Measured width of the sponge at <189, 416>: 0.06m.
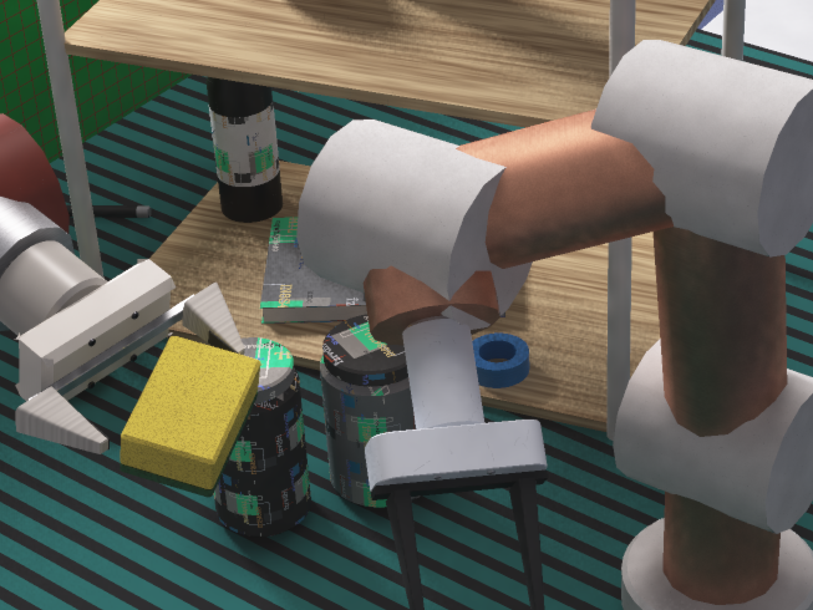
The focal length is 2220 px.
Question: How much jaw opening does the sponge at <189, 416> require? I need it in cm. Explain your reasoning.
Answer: True size ≈ 6.0 cm (your figure)
Answer: 6.0 cm
